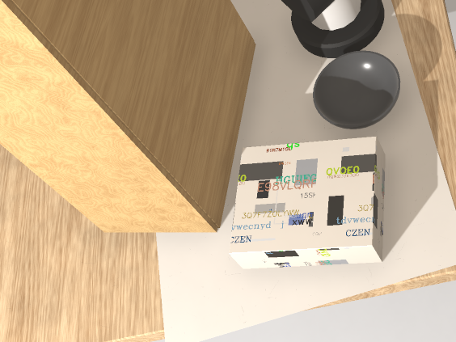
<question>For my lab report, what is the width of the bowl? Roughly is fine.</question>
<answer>Something like 5 in.</answer>
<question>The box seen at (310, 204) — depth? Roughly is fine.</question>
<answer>That's 46 in.</answer>
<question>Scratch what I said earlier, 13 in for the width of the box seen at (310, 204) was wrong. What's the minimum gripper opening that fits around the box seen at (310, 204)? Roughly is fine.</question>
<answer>I'd say 8 in.</answer>
